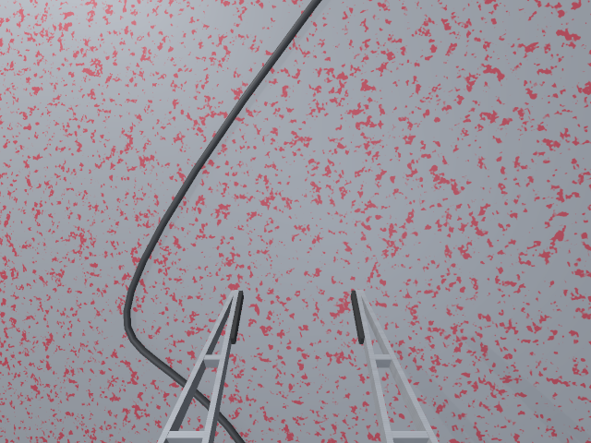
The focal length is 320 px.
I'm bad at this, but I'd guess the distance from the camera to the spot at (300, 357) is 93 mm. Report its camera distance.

Approx. 192 mm.

